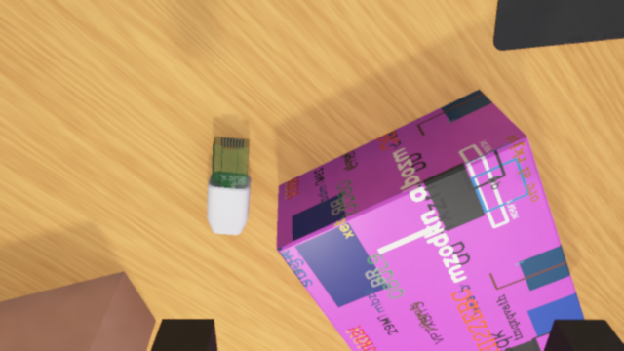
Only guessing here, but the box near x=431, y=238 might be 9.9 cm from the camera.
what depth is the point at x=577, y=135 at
16.5 cm
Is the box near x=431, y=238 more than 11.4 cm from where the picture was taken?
Yes
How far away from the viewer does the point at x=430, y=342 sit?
16.2 cm
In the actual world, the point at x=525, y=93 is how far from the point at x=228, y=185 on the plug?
10.5 cm
